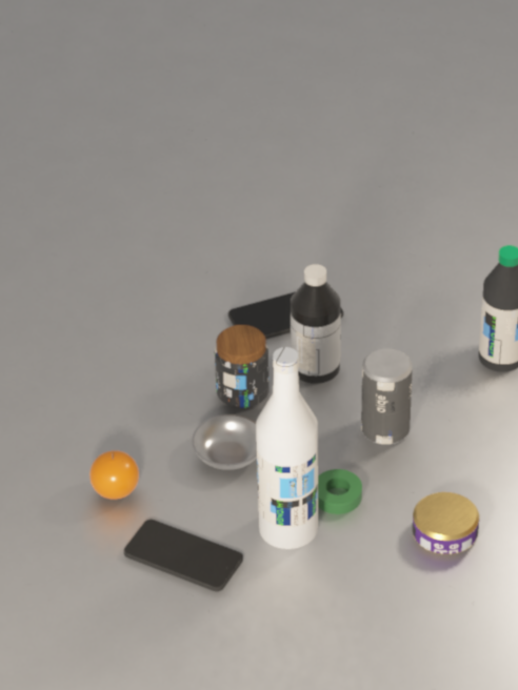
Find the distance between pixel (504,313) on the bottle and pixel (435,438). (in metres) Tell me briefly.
It comes to 0.19 metres.
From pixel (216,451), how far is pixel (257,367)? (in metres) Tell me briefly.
My estimate is 0.13 metres.
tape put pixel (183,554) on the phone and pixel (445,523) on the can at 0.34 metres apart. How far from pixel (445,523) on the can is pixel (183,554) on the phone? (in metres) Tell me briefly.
Based on your figure, 0.34 metres.
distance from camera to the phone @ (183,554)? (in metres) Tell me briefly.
The camera is 2.7 metres from the phone @ (183,554).
